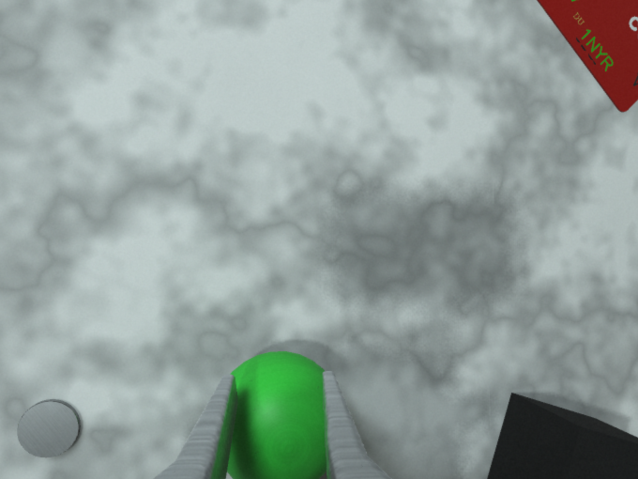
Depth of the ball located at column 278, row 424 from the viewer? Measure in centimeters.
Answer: Roughly 12.5 cm.
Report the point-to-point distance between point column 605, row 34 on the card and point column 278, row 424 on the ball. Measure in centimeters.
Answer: Roughly 21.2 cm.
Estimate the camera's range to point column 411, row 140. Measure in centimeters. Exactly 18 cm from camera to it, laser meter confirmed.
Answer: 18 cm.
